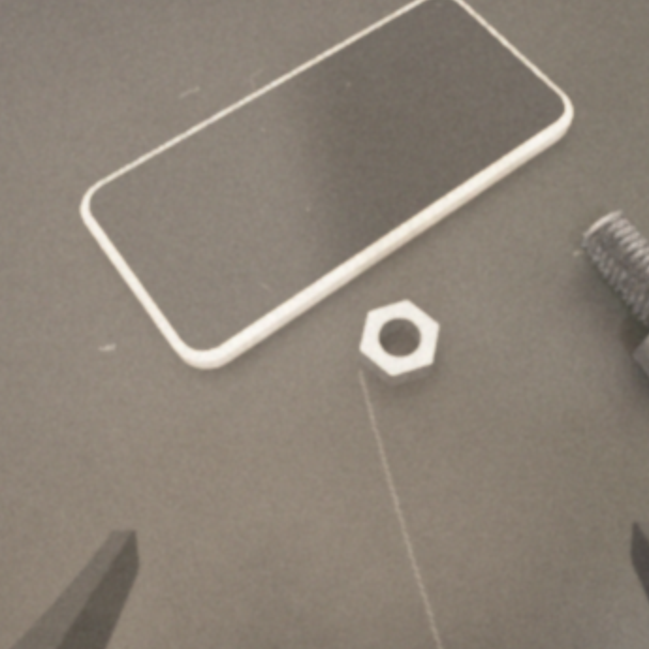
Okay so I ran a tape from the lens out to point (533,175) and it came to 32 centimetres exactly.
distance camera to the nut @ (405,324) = 28.9 centimetres.
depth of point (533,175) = 32 centimetres.
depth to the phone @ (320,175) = 31.3 centimetres.
